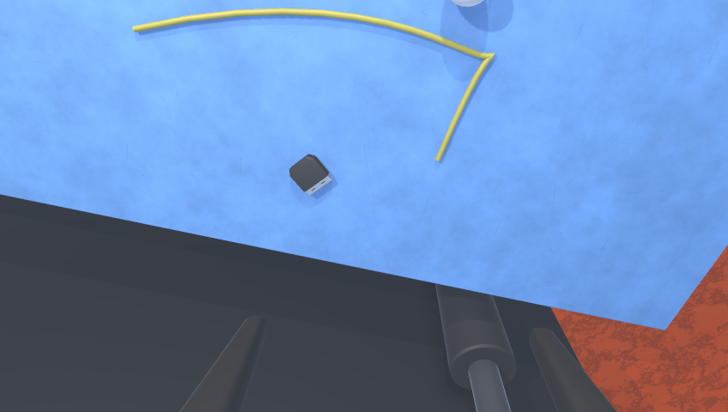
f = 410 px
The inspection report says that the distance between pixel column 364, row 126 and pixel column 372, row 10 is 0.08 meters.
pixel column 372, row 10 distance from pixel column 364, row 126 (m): 0.08
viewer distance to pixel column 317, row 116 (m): 0.31
